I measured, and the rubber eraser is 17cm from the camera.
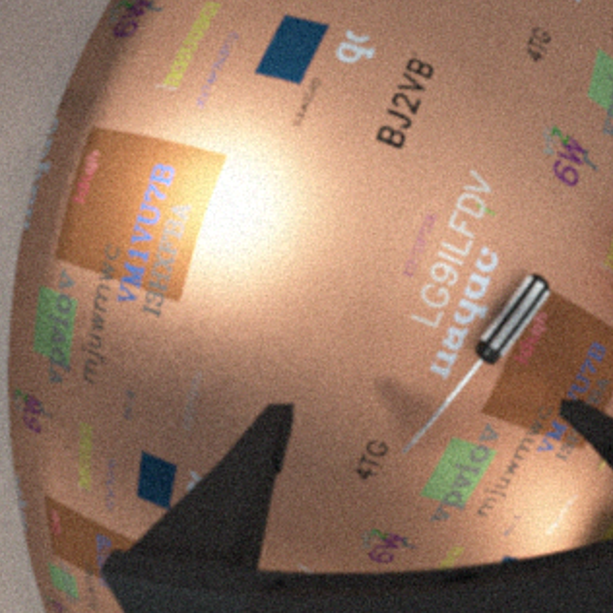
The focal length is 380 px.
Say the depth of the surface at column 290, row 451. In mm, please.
Approx. 242 millimeters.

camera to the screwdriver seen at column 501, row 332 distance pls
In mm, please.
Approx. 202 millimeters.

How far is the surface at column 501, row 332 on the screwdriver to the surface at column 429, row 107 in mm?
Approx. 143 millimeters.

